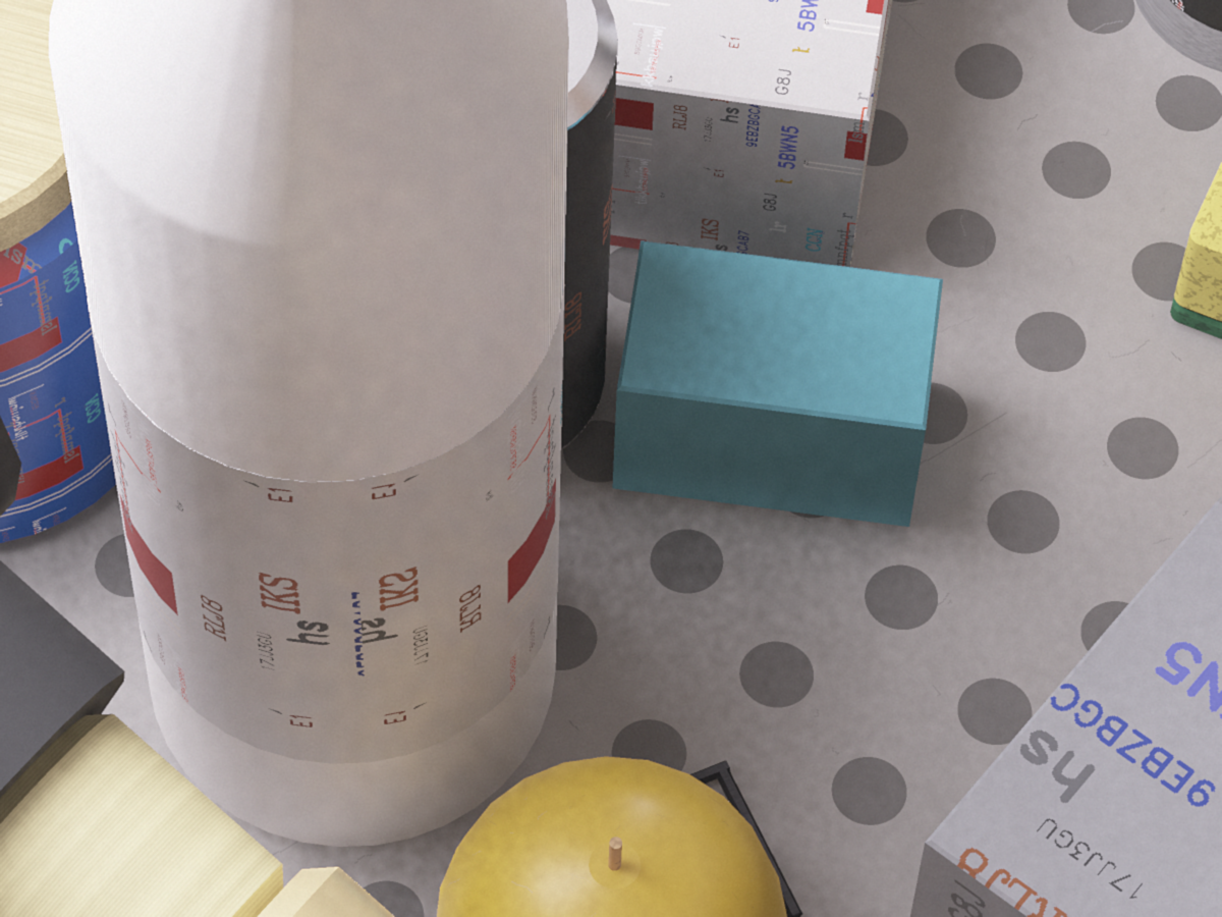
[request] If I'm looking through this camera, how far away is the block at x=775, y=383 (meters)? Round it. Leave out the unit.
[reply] 0.91
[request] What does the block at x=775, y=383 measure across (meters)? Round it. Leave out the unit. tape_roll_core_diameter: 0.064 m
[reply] 0.07
